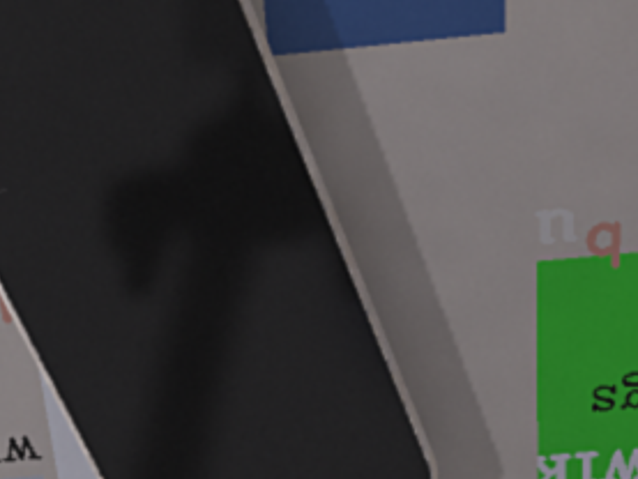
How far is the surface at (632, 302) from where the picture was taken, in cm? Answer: 18.6
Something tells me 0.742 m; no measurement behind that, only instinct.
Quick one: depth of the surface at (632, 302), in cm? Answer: 18.6
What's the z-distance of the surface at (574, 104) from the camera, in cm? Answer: 17.2
